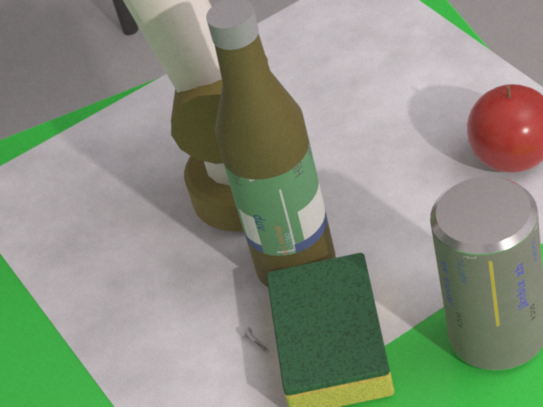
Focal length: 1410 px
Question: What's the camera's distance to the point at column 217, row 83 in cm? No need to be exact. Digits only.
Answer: 98

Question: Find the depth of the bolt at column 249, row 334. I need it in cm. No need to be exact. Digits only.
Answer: 99

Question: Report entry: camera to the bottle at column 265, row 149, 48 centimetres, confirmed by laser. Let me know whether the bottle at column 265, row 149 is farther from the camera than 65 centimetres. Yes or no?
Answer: No

